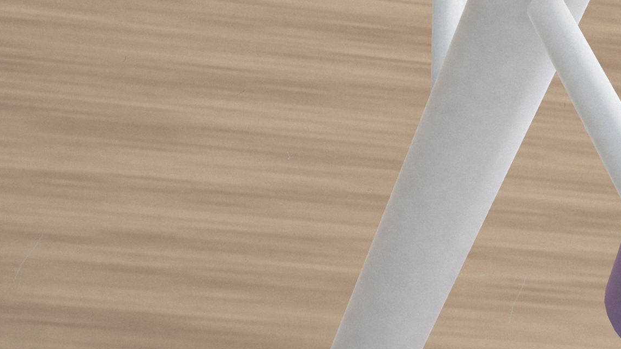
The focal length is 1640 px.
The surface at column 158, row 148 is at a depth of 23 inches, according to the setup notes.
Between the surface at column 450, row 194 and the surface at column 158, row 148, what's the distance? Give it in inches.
9.7 inches
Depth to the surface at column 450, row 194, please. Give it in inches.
13.9 inches
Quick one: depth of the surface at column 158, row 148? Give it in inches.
23 inches
